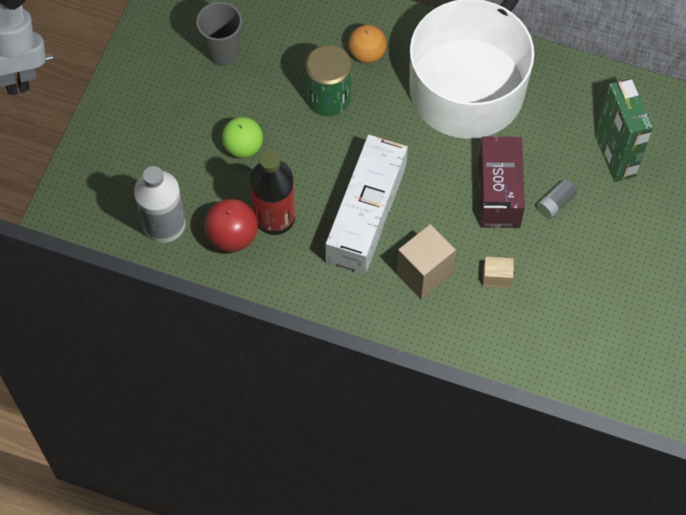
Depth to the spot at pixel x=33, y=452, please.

332 centimetres

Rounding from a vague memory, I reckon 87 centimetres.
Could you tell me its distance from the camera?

332 centimetres

